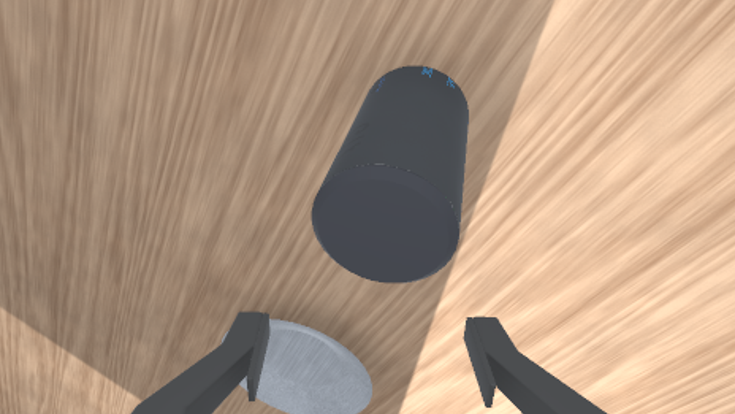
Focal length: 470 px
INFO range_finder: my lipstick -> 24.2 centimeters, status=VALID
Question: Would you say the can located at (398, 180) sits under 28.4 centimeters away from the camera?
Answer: Yes

